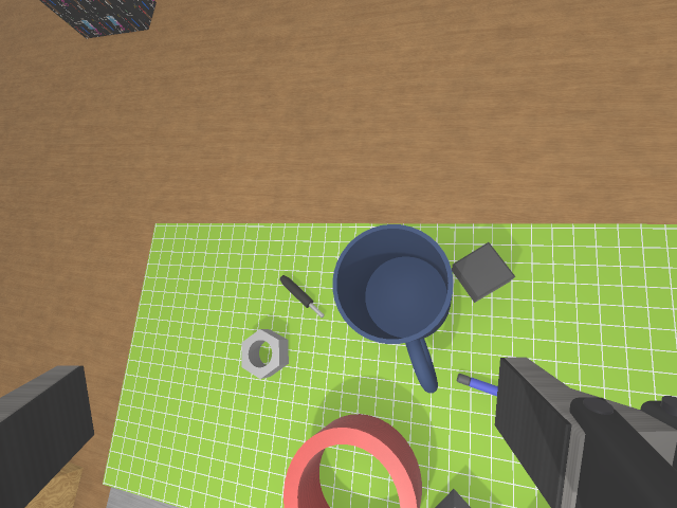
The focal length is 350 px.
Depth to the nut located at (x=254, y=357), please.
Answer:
335mm
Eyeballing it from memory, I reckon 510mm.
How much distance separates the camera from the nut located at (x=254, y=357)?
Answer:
335mm
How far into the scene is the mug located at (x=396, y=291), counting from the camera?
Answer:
316mm
